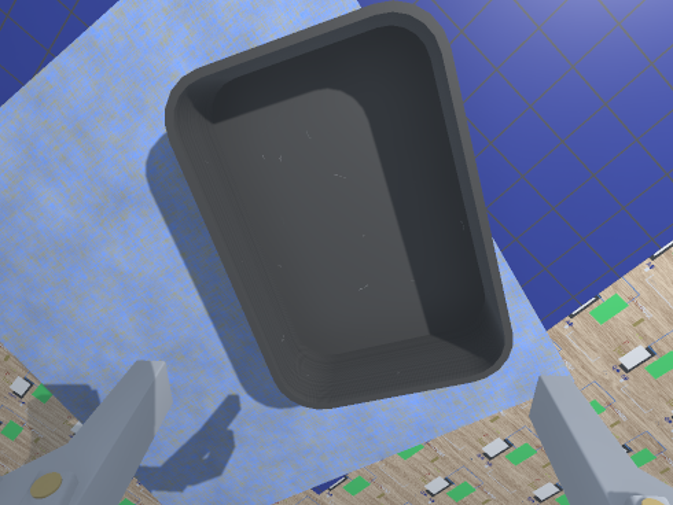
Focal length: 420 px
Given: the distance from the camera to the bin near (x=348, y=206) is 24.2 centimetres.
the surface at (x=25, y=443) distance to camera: 126.2 centimetres.
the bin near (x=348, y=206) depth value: 24.2 centimetres.
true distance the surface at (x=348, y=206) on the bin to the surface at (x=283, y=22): 10.2 centimetres.
